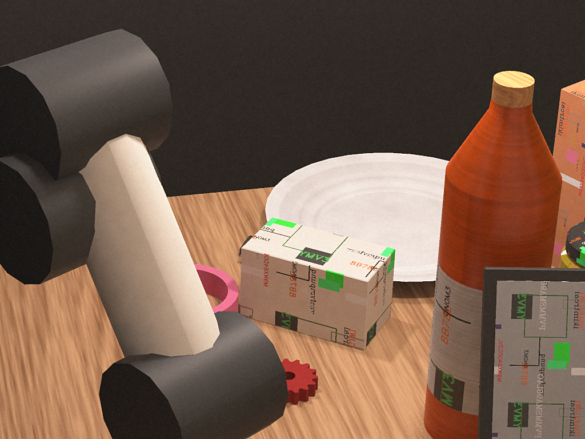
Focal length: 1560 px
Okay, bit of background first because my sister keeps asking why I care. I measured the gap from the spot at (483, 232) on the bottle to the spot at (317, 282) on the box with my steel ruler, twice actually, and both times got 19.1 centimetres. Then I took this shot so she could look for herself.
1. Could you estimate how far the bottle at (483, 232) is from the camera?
The camera sees the bottle at (483, 232) at a depth of 89.1 centimetres.
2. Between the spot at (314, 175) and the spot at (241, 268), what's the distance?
The straight-line distance between the spot at (314, 175) and the spot at (241, 268) is 20 centimetres.
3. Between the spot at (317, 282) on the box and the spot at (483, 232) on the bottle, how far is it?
The segment joining the spot at (483, 232) on the bottle and the spot at (317, 282) on the box has a length of 19.1 centimetres.
